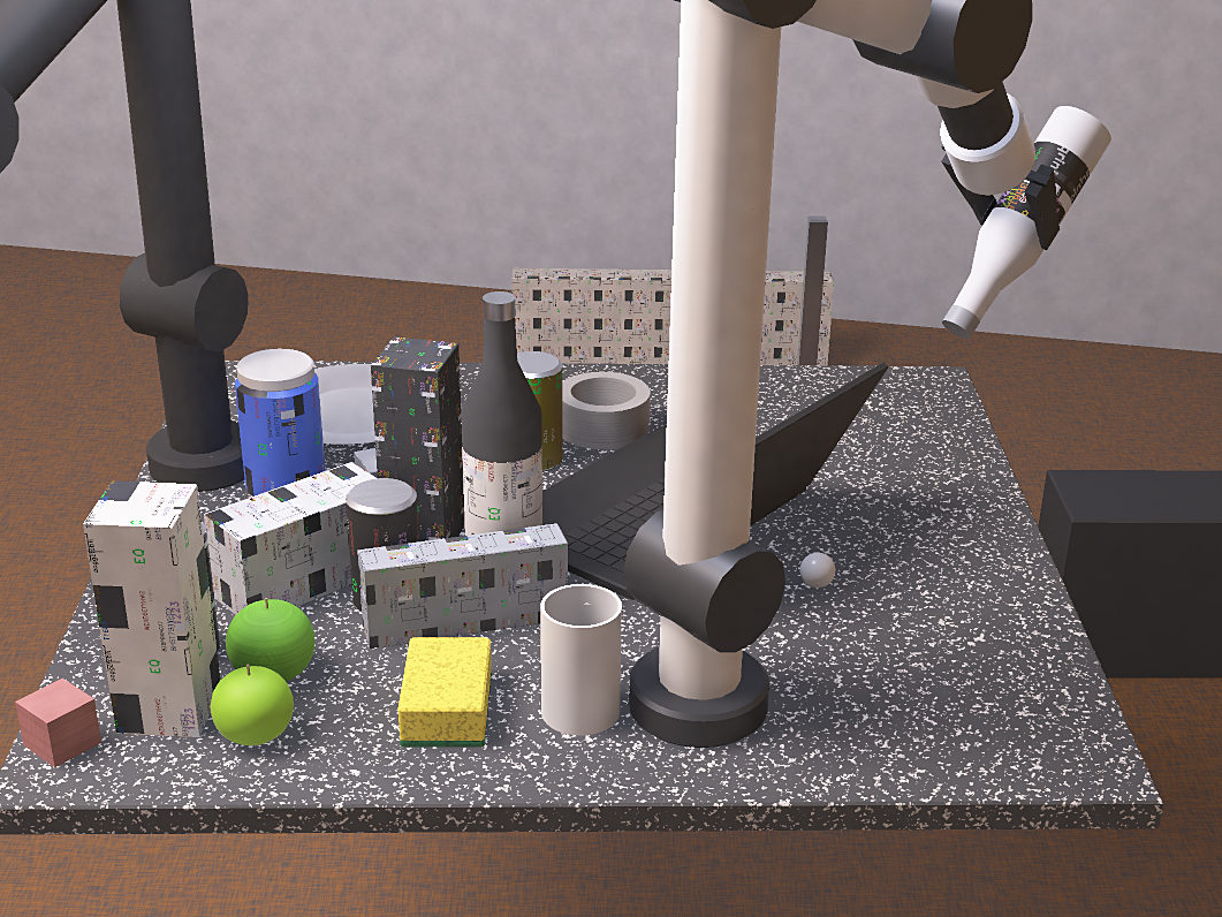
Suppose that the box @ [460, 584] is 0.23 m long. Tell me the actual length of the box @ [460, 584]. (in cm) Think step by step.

True size ≈ 23.0 cm (given)
No estimate is needed, so the answer is 23.0 cm.
